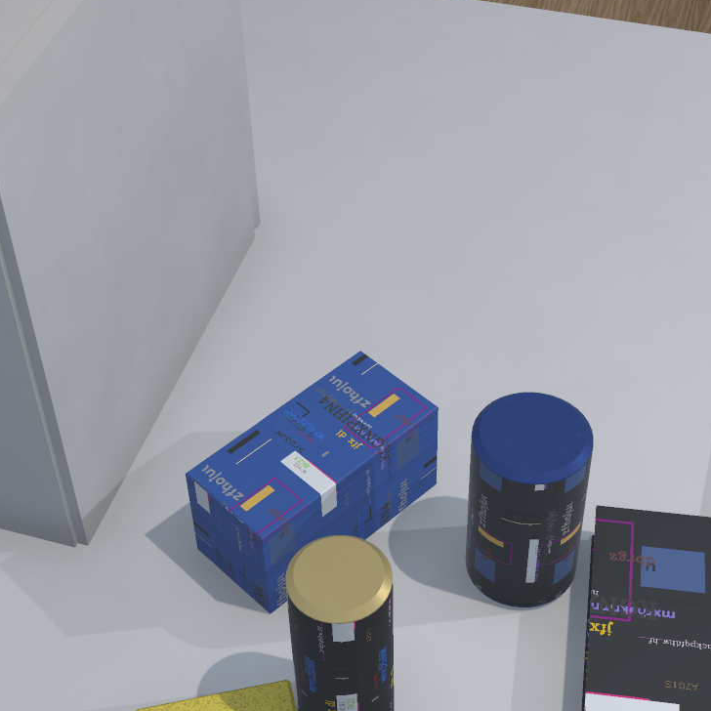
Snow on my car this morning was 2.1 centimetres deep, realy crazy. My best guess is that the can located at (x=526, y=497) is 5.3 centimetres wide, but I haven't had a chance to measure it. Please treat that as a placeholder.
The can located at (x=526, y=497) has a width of 6.3 centimetres.
